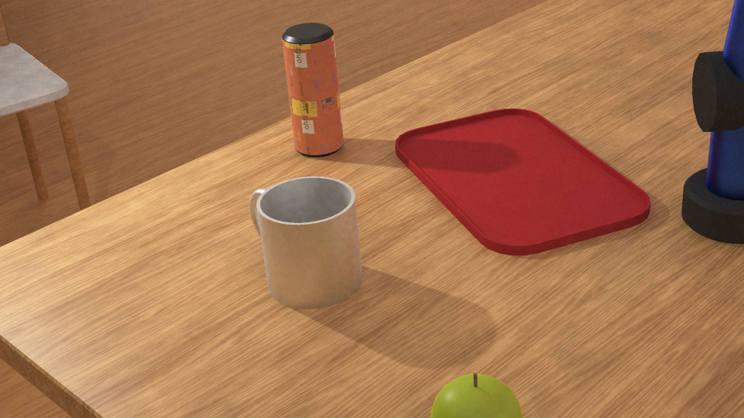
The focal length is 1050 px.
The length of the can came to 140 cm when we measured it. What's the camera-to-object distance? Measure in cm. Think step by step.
140 cm can't be right, so I'll go by the picture.
Physical size ≈ 14.0 cm
Edge pixels: (306, 23), (321, 156)
Apparent size = √((321 − 306)² + (156 − 23)²) = 134 px
Distance from the camera = focal length × physical size / apparent size = 1050 × 14.0 / 134 = 109.7 cm
